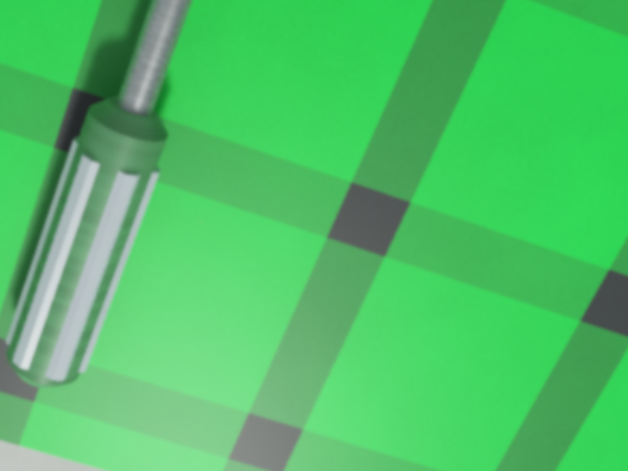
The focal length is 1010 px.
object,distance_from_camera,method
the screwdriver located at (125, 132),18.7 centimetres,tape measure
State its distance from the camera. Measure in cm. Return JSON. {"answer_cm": 18.7}
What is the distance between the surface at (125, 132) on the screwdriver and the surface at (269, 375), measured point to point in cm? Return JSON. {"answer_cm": 7.3}
